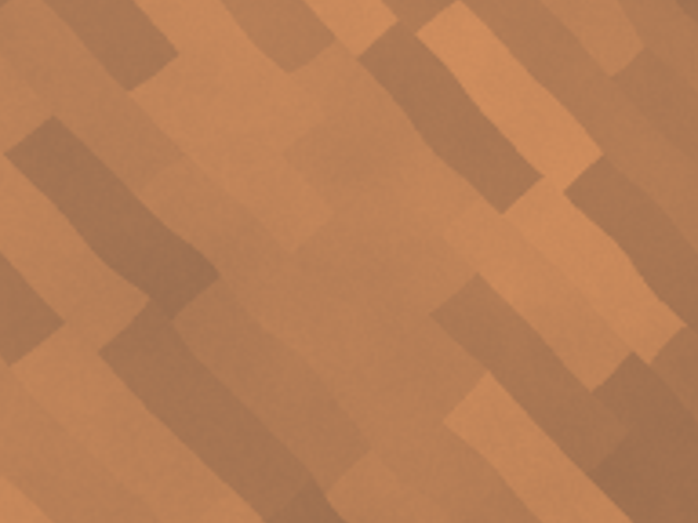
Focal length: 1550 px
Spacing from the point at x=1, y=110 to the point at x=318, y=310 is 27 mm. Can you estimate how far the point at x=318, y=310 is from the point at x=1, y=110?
27 mm
